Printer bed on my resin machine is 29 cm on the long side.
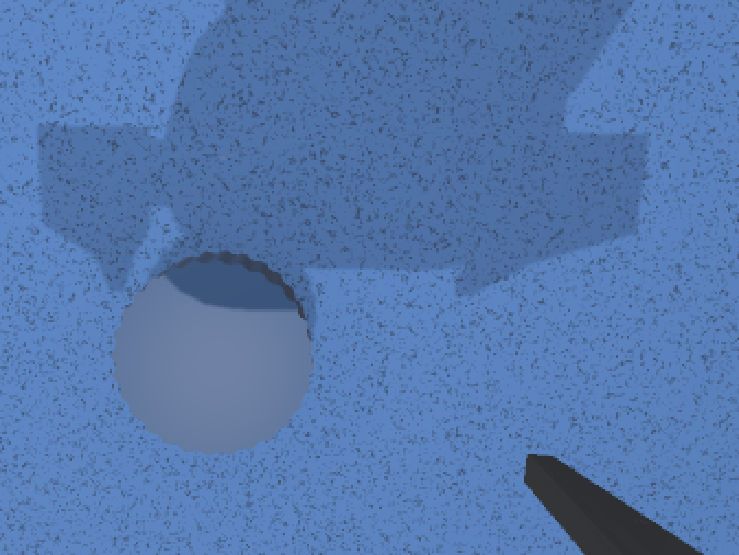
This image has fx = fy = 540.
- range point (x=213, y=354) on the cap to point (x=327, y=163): 6.1 cm
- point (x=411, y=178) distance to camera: 15.7 cm
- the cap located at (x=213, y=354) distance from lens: 12.9 cm
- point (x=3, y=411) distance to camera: 14.3 cm
